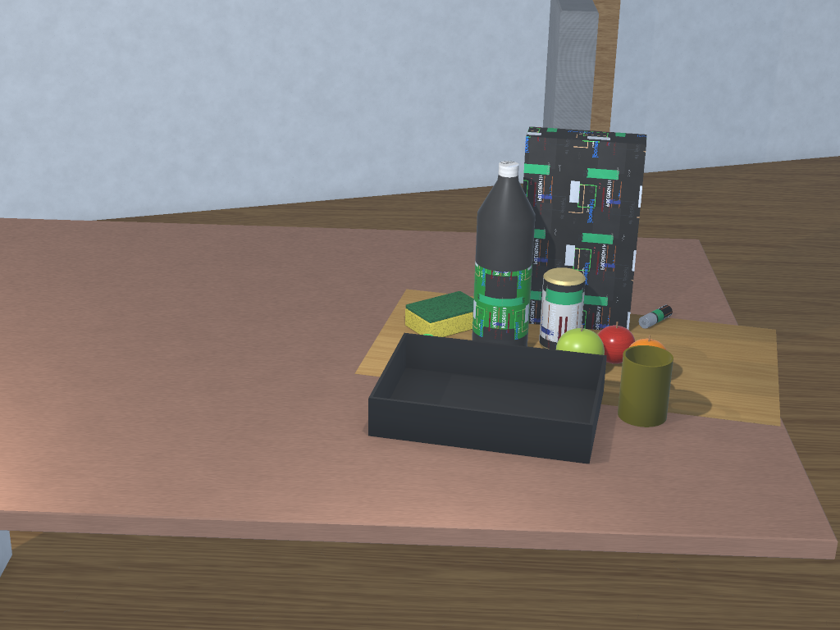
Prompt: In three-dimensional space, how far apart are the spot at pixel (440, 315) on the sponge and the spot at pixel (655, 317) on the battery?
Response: 0.36 meters

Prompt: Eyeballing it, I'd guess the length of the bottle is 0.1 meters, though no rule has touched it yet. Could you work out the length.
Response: 0.28 meters

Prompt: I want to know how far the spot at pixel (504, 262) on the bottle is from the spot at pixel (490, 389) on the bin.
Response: 0.19 meters

